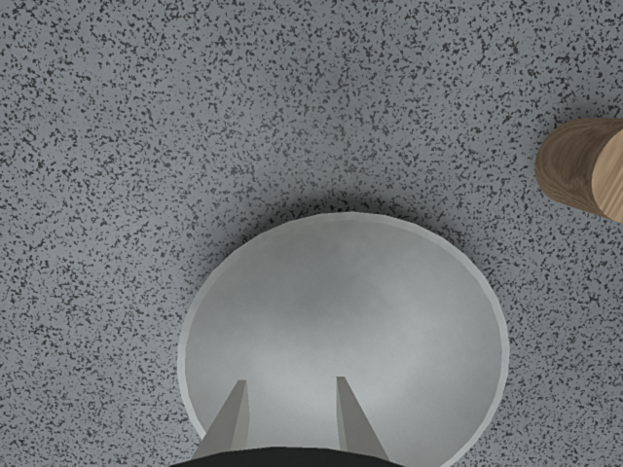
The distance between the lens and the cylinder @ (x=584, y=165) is 0.143 metres.
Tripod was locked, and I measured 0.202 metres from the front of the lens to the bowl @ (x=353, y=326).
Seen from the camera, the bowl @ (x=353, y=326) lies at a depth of 0.202 metres.
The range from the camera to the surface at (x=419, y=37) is 0.172 metres.
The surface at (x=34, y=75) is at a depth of 0.172 metres.
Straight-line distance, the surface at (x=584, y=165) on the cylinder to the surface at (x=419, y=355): 0.111 metres.
